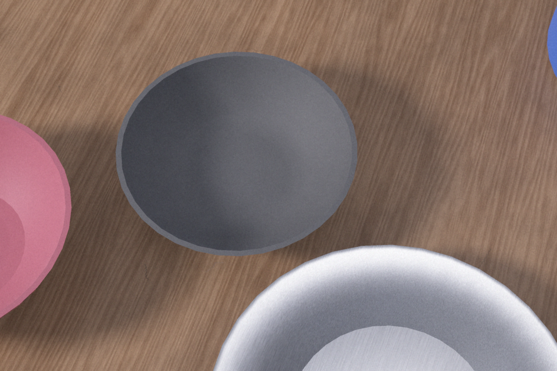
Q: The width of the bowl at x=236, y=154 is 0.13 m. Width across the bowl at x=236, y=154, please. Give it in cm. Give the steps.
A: True size = 13.0 cm (your figure)
There's nothing to calculate: the width is 13.0 cm.
